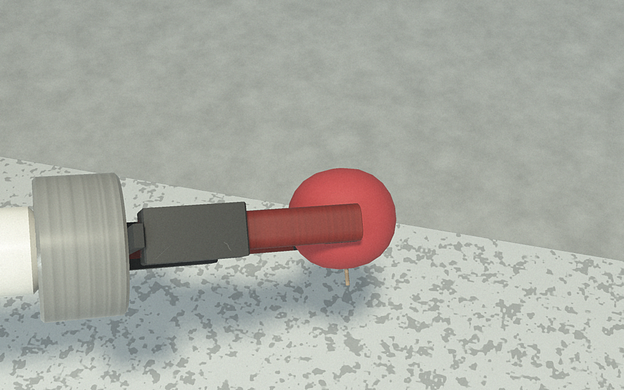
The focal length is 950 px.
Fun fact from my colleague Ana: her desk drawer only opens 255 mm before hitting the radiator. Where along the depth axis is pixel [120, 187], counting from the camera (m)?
That's 0.522 m.
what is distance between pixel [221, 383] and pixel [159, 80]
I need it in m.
Close to 1.302 m.
